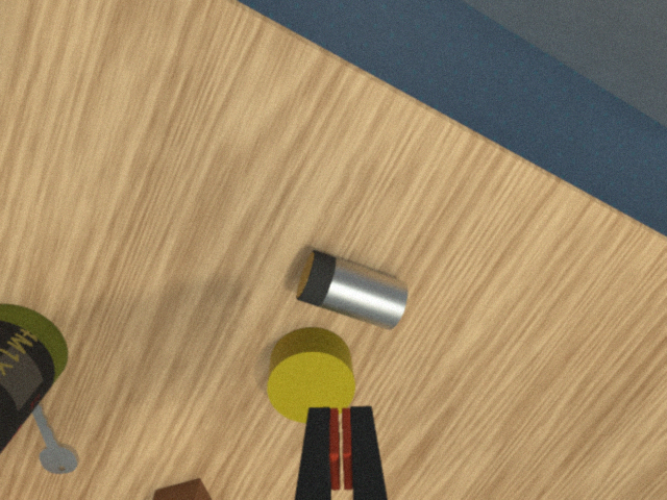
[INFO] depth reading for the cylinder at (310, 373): 241 mm.
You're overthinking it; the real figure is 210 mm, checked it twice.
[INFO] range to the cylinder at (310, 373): 210 mm.
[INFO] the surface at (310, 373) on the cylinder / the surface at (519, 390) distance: 115 mm.
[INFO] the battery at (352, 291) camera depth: 194 mm.
